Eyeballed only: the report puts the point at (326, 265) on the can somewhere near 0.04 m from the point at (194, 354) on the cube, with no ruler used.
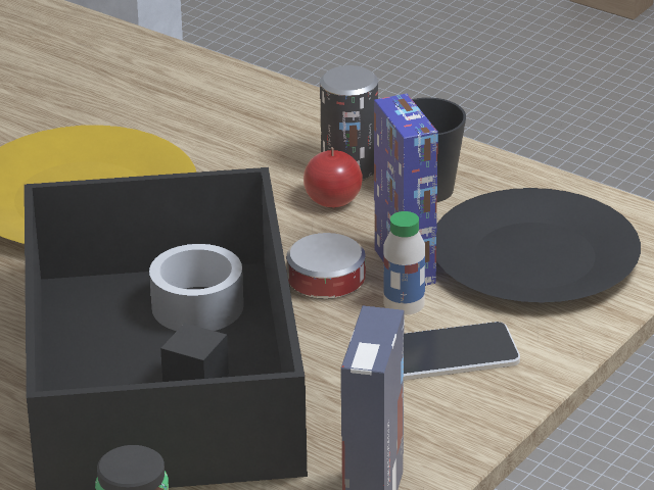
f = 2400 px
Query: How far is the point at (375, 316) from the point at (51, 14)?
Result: Approx. 1.07 m.
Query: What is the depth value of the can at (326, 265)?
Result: Approx. 2.55 m.
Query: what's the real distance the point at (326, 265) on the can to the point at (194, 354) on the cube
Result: Approx. 0.23 m.
